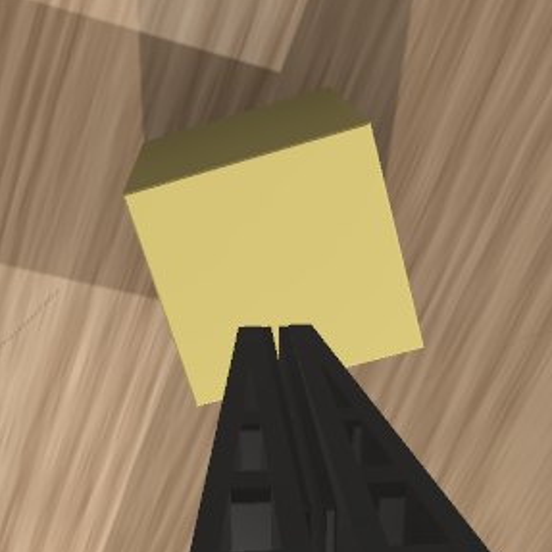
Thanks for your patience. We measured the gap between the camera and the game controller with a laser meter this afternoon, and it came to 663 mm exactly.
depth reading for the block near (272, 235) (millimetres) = 135
